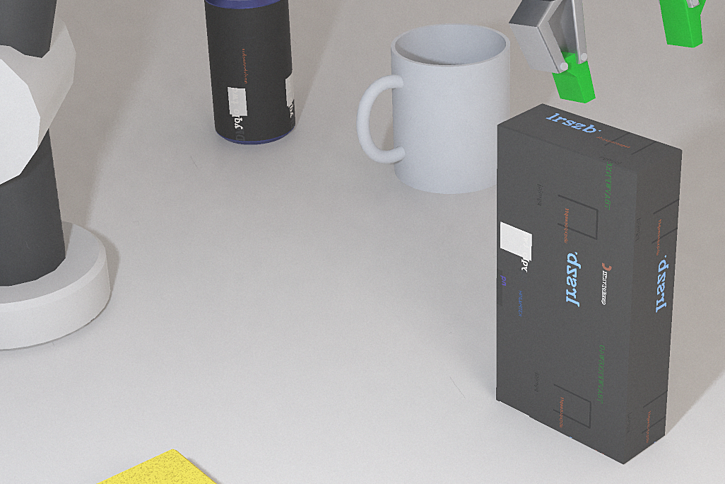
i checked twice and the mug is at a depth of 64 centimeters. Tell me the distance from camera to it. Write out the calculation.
Depth ≈ 64.0 cm (from the question)
So the depth is 64.0 cm.
